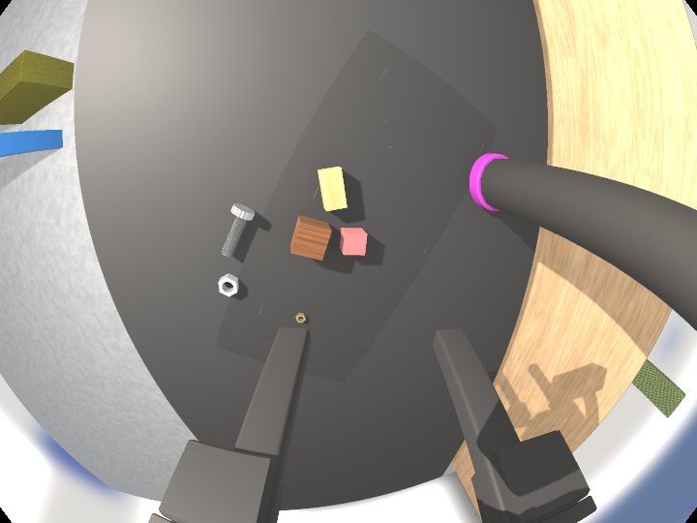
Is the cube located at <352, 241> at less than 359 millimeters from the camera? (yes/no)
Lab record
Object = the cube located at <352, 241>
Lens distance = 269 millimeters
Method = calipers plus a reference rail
yes
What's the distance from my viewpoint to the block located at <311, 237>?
Depth: 249 millimeters.
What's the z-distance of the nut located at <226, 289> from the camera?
The depth is 278 millimeters.
